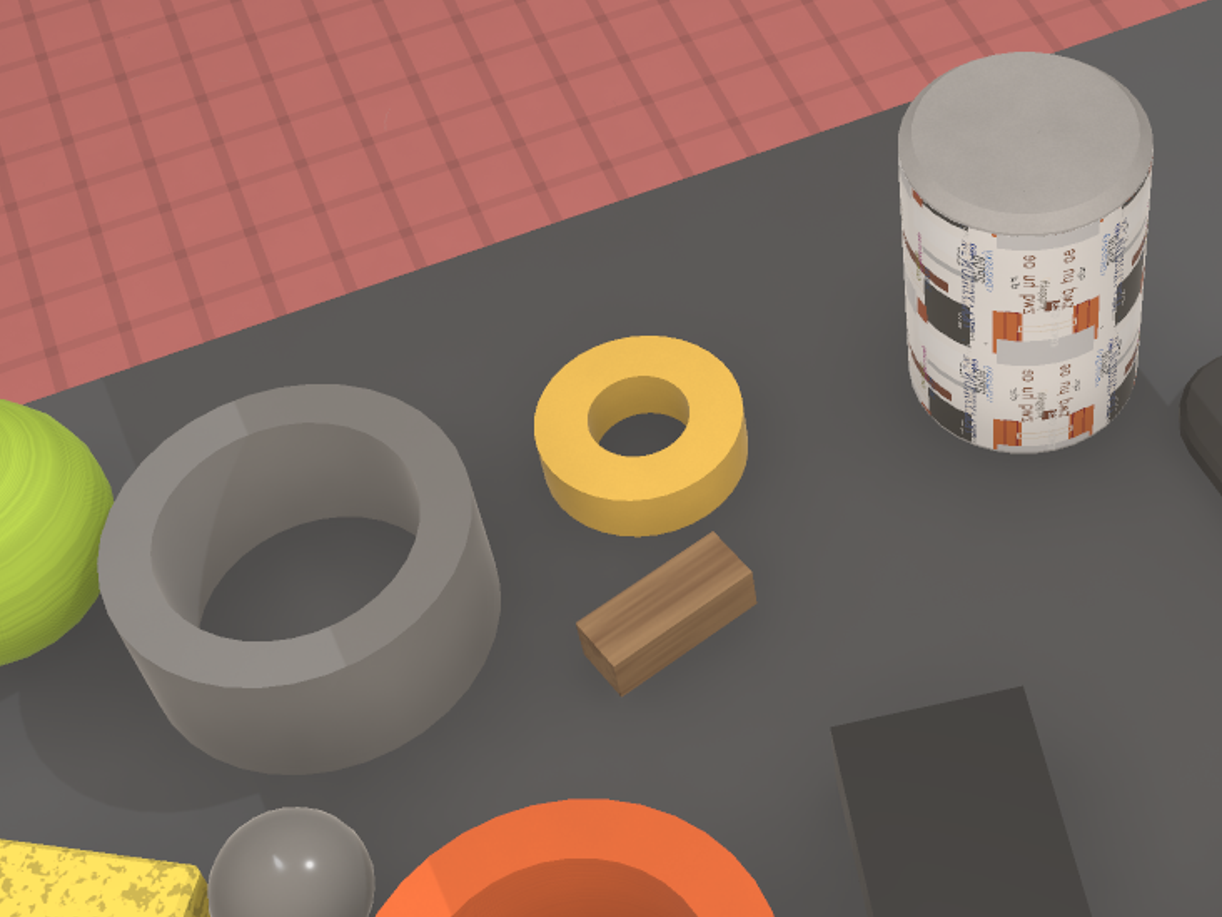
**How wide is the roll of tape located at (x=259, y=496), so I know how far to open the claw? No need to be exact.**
10 cm.

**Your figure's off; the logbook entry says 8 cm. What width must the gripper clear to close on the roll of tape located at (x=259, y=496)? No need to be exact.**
8 cm.

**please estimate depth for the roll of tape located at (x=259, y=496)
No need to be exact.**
54 cm.

